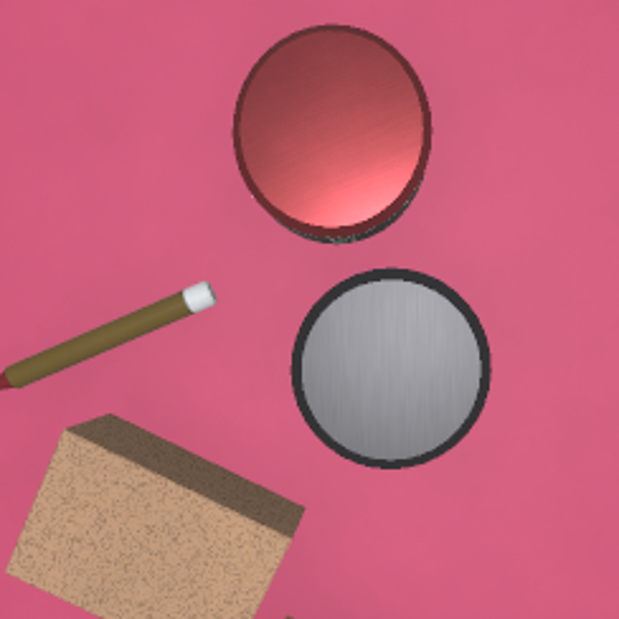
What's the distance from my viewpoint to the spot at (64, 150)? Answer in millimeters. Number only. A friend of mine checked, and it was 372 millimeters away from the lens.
372

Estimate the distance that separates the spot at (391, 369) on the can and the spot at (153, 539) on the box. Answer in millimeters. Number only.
146

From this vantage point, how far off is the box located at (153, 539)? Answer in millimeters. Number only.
307

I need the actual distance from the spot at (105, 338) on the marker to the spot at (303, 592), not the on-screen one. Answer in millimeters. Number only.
161

